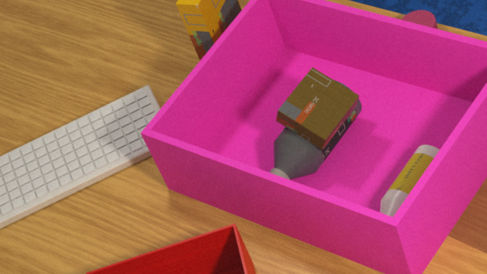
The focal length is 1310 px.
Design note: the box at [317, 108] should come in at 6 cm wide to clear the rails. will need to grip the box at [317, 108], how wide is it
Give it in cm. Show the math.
Distance ≈ 172.2 cm
Edge pixels: (292, 92), (342, 123)
Span in pixels = √((342 - 292)² + (123 - 92)²) = 59 px
Actual span = distance · span in pixels / focal length = 172.2 · 59 / 1310 = 7.8 cm
